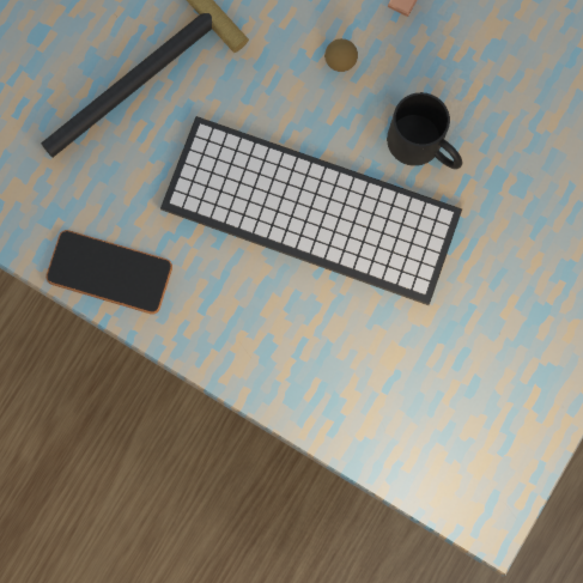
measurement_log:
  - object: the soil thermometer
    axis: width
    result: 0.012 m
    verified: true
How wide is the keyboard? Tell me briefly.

Somewhere near 0.13 m.

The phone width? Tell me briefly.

0.07 m or so.

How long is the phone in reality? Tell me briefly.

close to 0.15 m

